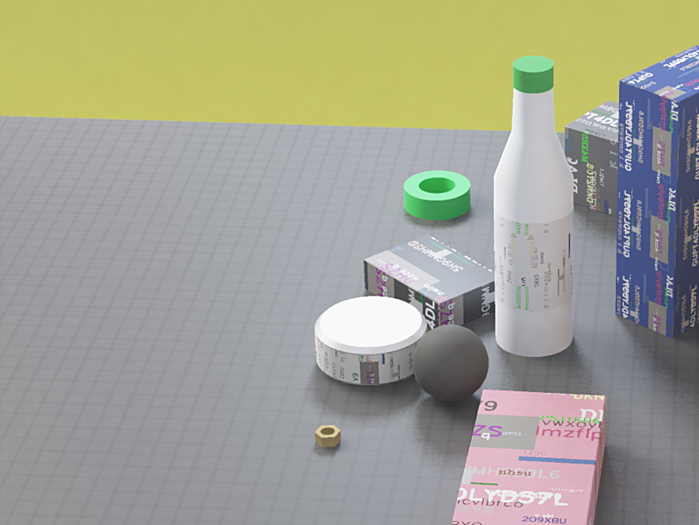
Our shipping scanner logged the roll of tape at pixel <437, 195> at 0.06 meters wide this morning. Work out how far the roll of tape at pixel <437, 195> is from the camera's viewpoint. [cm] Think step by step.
Actual size: about 6.0 cm (given)
Opposite edges: (404, 195), (470, 195)
Size in pixels = 470 - 404 = 66 px
Focal length: about 2350 px
Depth = focal length * actual size / size in pixels = 2350 * 6.0 / 66 = 213.6 cm
